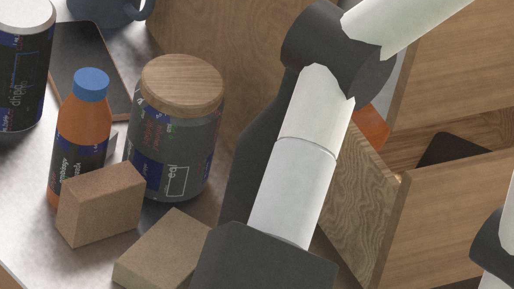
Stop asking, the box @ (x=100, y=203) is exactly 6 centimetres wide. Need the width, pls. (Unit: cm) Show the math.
True size ≈ 6.0 cm (given)
There's nothing to calculate: the width is 6.0 cm.
